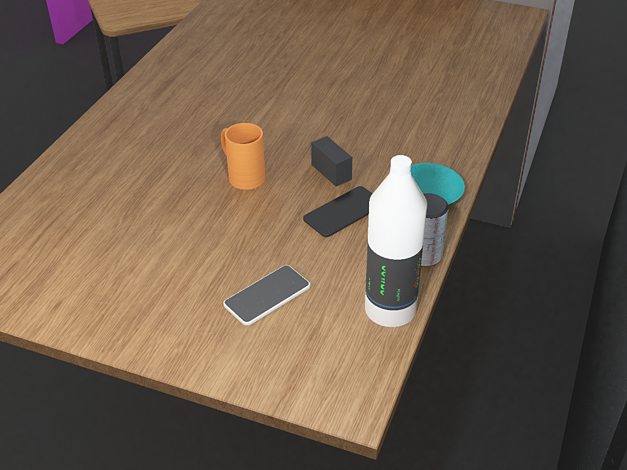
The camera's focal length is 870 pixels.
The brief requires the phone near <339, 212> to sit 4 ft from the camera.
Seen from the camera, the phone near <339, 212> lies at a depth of 5 ft.
